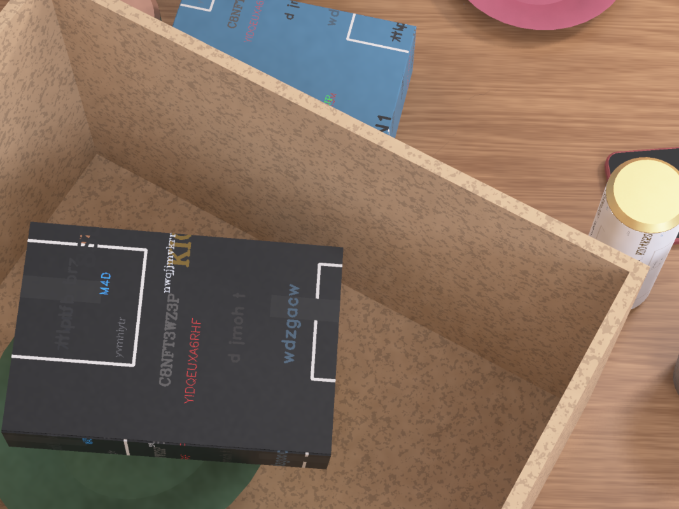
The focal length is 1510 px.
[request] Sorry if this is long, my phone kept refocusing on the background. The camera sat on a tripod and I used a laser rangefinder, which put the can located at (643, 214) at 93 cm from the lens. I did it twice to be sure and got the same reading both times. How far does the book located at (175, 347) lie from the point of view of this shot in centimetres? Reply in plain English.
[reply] The camera depth at the book located at (175, 347) is 86.8 cm.
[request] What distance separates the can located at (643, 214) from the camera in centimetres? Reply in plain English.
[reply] The camera depth at the can located at (643, 214) is 93 cm.
